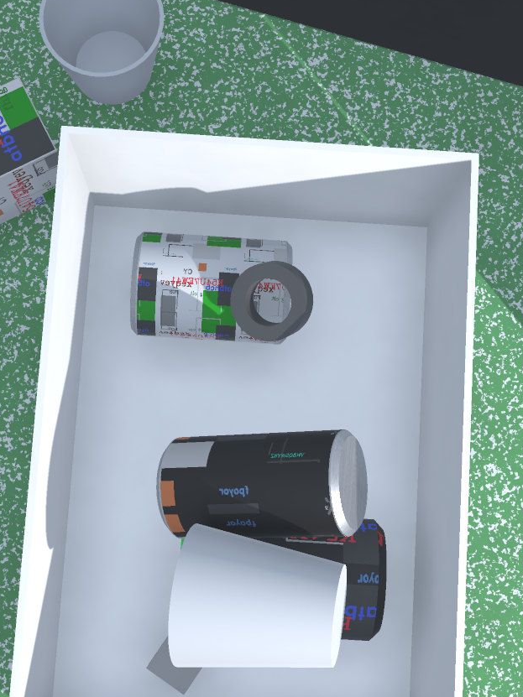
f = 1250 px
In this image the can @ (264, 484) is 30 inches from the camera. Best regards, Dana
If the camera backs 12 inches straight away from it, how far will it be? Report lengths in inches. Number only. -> 42
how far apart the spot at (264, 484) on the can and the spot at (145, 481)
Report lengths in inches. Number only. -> 6.5
